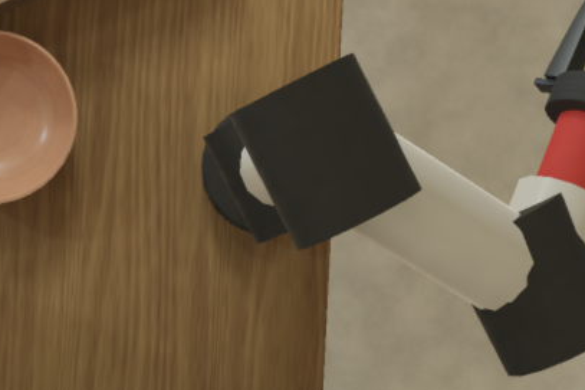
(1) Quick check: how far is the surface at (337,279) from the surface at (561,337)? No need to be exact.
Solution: 1.3 meters
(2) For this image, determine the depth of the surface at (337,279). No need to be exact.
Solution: 2.5 meters
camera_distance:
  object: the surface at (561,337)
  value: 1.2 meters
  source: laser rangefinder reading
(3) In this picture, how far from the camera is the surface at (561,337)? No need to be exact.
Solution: 1.2 meters
